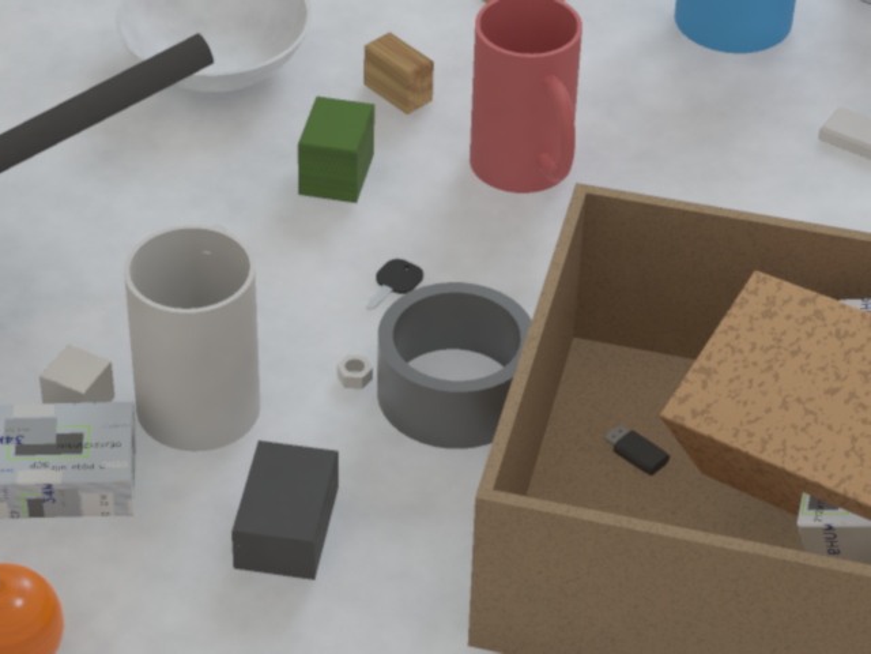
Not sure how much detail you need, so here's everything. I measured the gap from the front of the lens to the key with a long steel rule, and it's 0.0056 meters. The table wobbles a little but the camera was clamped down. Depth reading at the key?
Roughly 1.54 meters. The 0.0056 meters figure must have the wrong number or unit.

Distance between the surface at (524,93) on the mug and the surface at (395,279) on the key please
0.15 meters

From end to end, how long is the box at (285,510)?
0.08 meters

